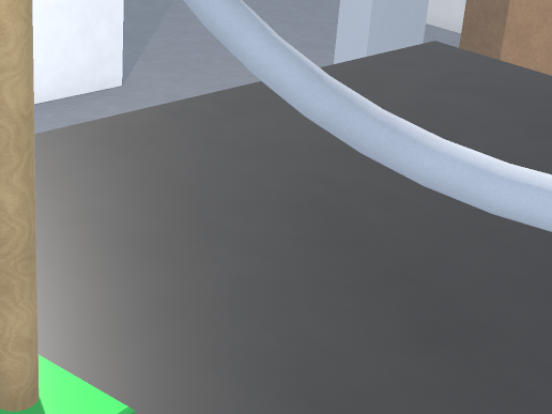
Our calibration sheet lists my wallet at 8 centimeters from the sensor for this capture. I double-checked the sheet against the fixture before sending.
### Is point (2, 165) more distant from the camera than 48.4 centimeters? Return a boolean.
false

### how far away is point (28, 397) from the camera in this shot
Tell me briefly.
The camera is separated from point (28, 397) by 38.7 centimeters.

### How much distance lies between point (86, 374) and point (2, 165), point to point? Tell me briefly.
Taking depth into account, point (86, 374) and point (2, 165) are 12.8 centimeters apart.

